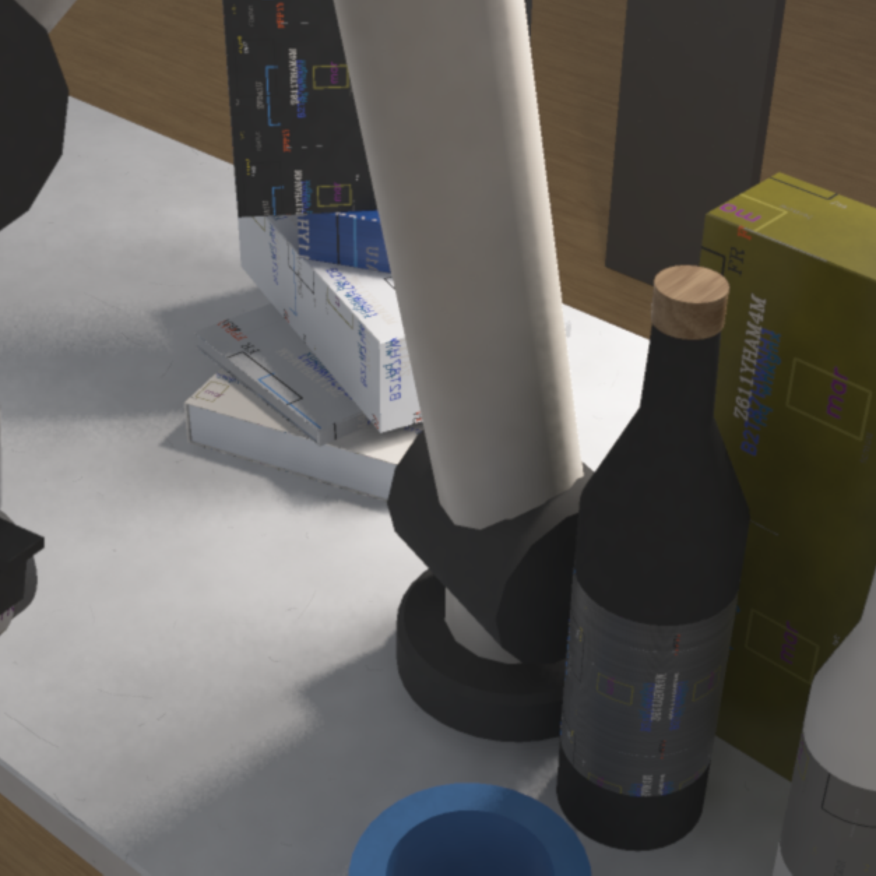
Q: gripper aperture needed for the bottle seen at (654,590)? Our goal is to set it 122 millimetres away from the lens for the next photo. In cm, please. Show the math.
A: Distance from the camera ≈ 69.4 cm
Endpoints: (575, 545), (741, 571)
Size in the image = sqrt((741 - 575)^2 + (571 - 545)^2) = 168 px
Focal length ≈ 1570 px
Real size = distance from the camera * size in the image / focal length = 69.4 * 168 / 1570 = 7.4 cm
